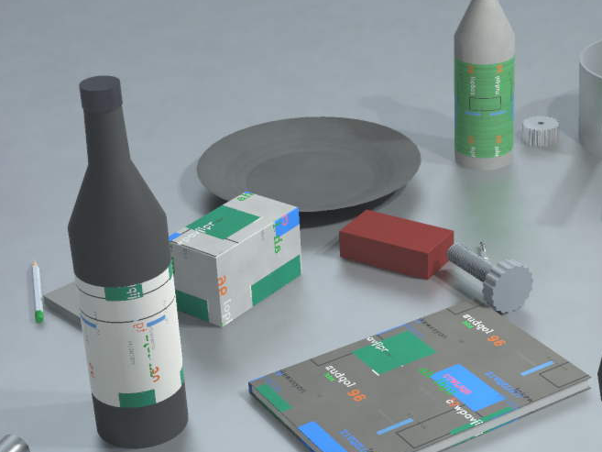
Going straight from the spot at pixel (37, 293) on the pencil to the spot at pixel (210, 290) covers 184 millimetres.
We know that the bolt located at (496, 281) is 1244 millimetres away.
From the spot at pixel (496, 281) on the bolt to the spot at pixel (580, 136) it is 385 millimetres.
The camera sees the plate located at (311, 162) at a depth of 1556 millimetres.
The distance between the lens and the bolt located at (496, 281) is 1244 millimetres.
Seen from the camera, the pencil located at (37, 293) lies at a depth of 1330 millimetres.
